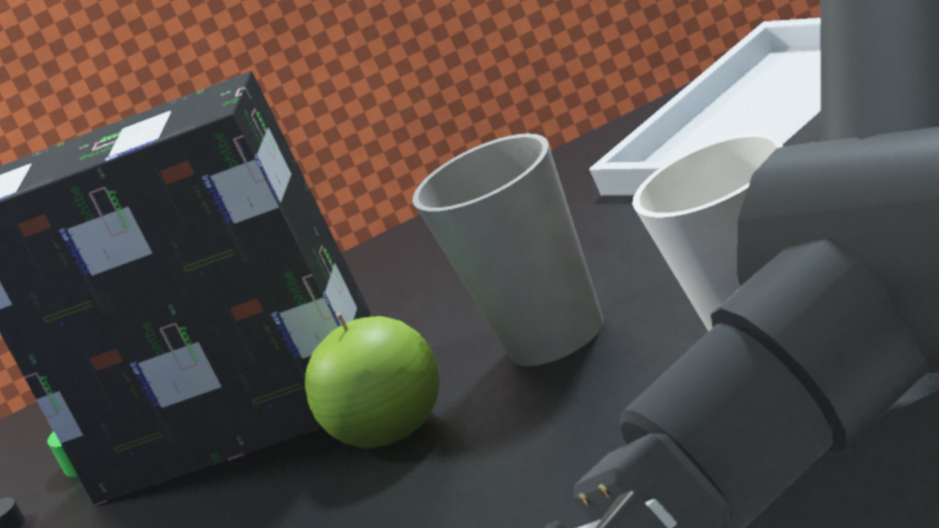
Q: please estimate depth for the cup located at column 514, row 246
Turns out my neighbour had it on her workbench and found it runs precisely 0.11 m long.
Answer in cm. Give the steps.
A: Real span: about 11.0 cm (given)
Endpoints: (467, 152), (586, 343)
Span in pixels = sqrt((586 - 467)^2 + (343 - 152)^2) = 225 px
Focal length: about 3060 px
Depth = focal length * real span / span in pixels = 3060 * 11.0 / 225 = 149.6 cm
